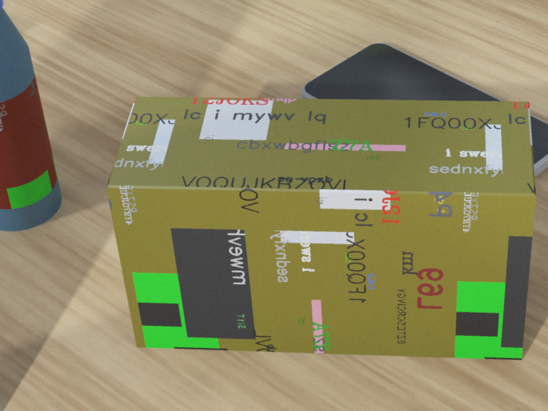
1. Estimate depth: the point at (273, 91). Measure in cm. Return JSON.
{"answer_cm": 74.4}
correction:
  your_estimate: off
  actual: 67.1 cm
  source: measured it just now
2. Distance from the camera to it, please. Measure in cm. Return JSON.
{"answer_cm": 67.1}
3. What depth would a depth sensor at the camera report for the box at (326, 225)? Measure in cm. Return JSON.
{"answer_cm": 48}
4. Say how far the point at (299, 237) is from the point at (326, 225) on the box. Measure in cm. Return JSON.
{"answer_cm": 1.2}
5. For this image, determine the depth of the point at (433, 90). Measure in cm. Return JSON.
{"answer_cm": 65}
